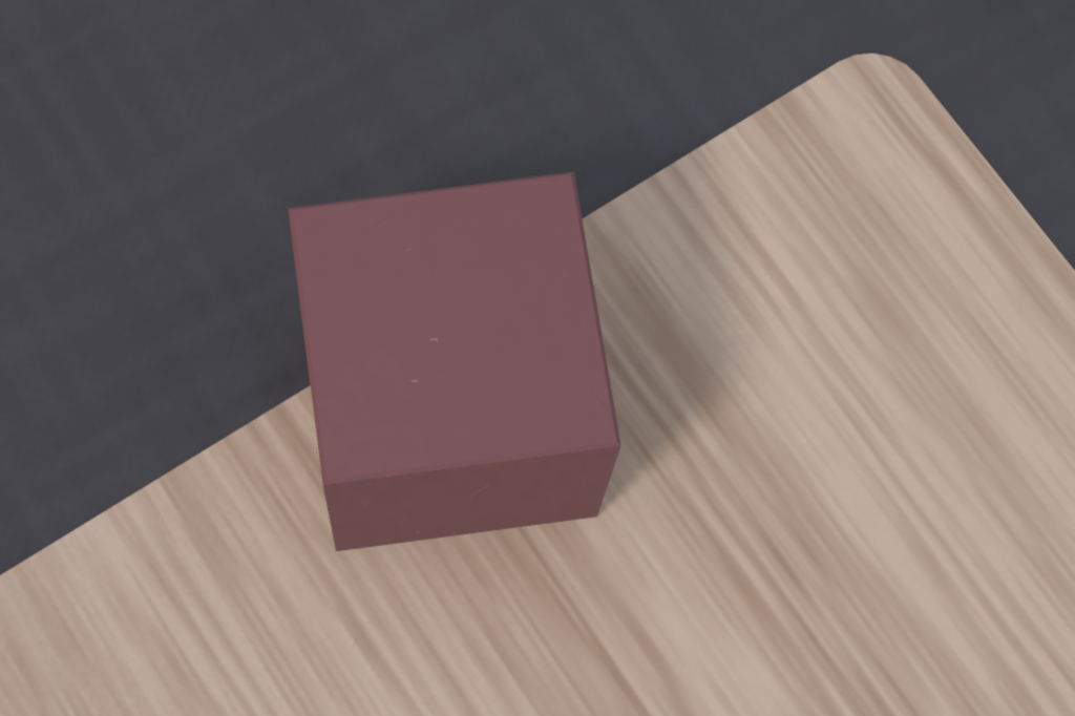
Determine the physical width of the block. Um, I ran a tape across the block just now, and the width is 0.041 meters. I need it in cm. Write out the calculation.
Actual size ≈ 4.1 cm (given)
No estimate is needed, so the answer is 4.1 cm.
